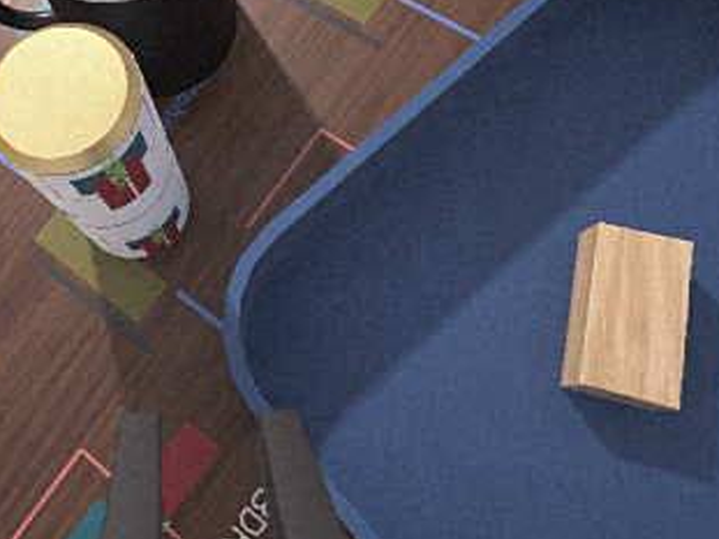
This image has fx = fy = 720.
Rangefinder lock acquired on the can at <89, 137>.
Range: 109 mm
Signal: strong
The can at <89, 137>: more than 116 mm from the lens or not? No.
